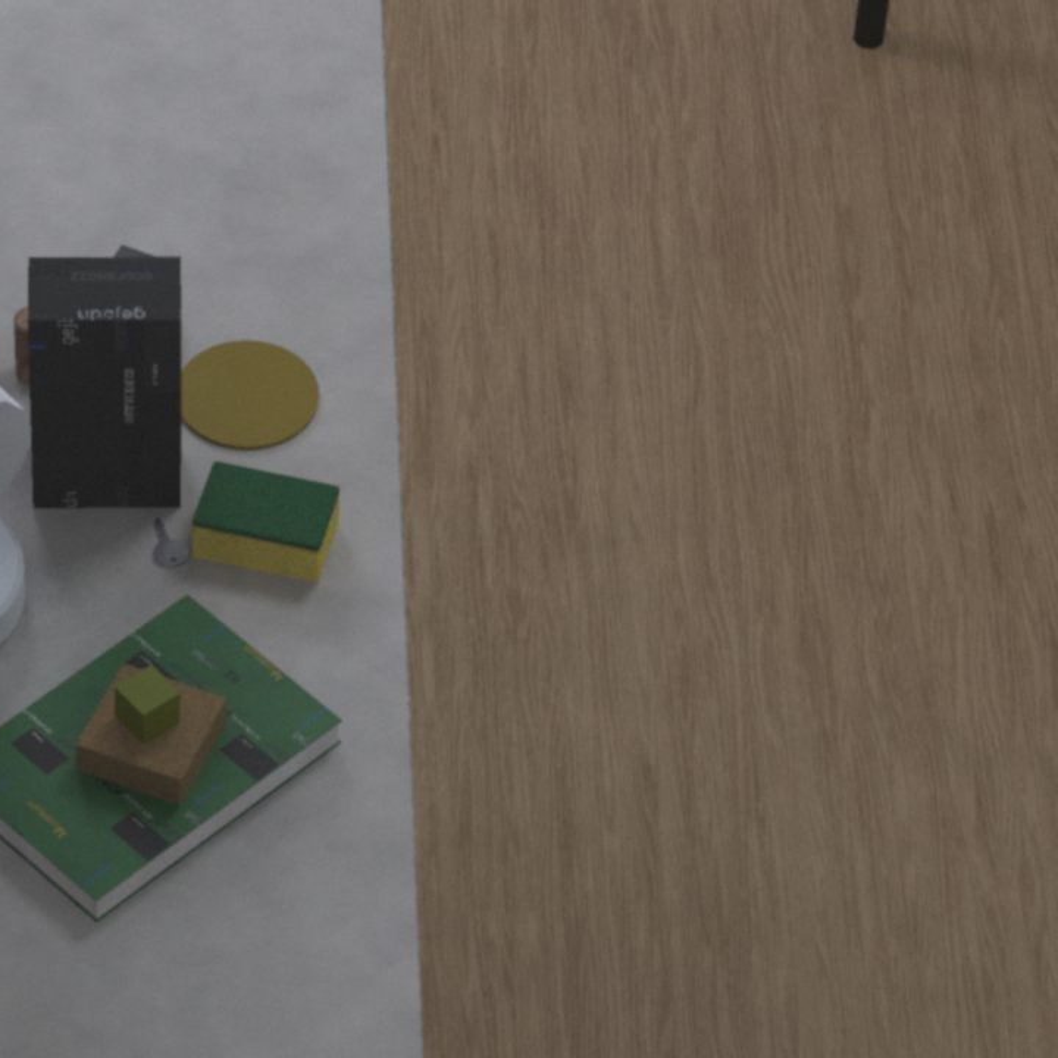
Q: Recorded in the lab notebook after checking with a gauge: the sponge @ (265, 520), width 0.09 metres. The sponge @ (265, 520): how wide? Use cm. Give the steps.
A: Physical size ≈ 9.0 cm (given)
There's nothing to calculate: the width is 9.0 cm.
